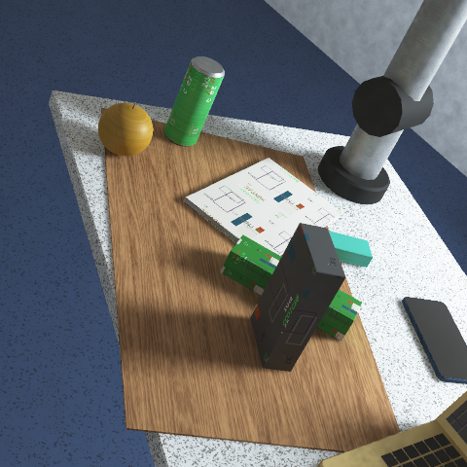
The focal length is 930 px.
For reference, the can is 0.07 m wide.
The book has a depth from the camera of 1.91 m.
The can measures 0.07 m across.
